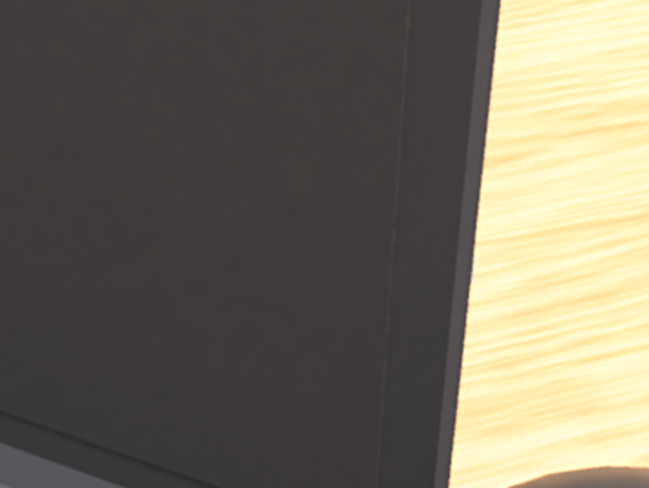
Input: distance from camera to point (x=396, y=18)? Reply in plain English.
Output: In camera coordinates, point (x=396, y=18) has a depth of 175 mm.
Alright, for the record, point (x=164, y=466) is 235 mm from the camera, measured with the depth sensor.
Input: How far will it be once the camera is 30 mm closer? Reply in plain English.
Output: That comes to 205 mm.
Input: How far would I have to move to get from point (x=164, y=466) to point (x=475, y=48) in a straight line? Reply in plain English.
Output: Going straight from point (x=164, y=466) to point (x=475, y=48) covers 97 mm.
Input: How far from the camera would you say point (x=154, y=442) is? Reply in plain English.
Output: The depth of point (x=154, y=442) is 233 mm.
